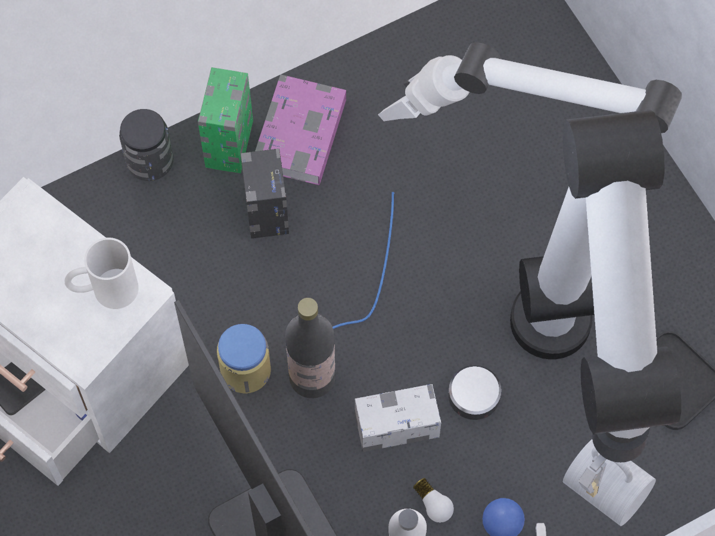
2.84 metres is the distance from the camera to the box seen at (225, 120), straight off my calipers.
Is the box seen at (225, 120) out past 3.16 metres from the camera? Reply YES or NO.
NO
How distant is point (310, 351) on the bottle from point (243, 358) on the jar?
It comes to 0.13 metres.
